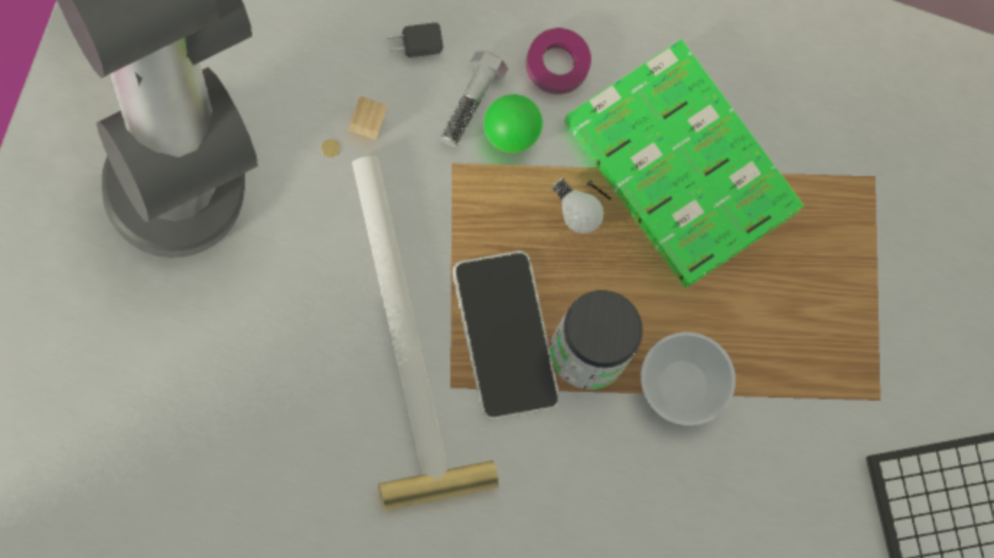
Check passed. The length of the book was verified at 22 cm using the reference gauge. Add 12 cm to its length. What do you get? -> 34 cm
